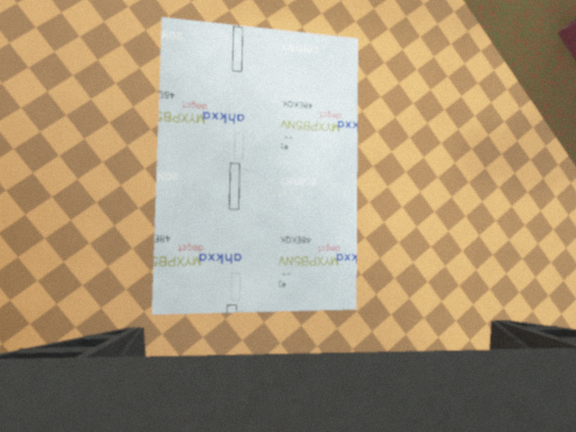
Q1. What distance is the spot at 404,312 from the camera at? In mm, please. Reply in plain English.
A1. About 421 millimetres.

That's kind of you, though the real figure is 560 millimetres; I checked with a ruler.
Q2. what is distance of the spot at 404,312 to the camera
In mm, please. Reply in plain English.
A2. The camera is 560 millimetres from the spot at 404,312.

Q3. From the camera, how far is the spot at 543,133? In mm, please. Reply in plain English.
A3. The camera is 615 millimetres from the spot at 543,133.

